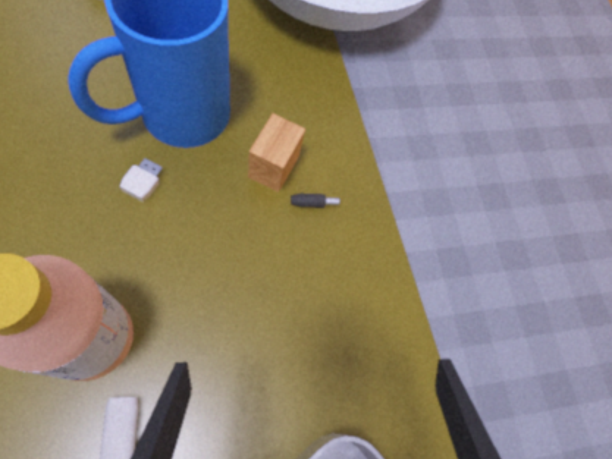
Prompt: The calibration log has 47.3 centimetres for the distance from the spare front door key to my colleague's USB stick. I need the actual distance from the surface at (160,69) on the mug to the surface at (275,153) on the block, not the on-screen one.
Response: ~8.6 centimetres

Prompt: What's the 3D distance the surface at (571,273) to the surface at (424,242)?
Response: ~11.6 centimetres

